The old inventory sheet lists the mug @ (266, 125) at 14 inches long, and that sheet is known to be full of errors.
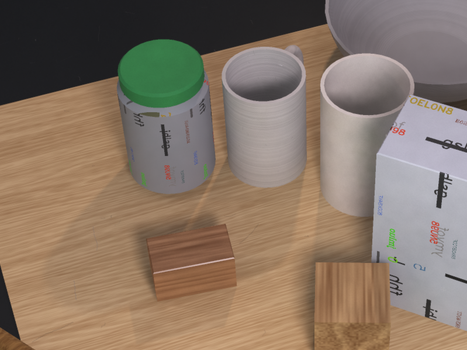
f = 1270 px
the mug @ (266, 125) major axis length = 5 inches
